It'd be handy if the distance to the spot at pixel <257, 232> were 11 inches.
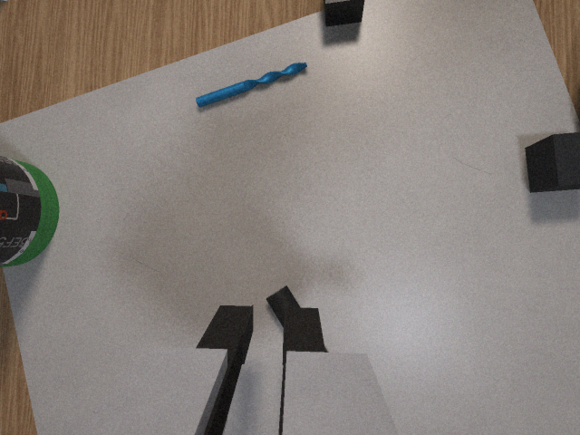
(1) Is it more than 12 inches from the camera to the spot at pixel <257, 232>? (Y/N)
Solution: N
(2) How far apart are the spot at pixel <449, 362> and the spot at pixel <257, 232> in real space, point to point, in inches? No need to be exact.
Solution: 5 inches
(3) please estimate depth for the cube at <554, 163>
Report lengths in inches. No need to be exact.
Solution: 7 inches
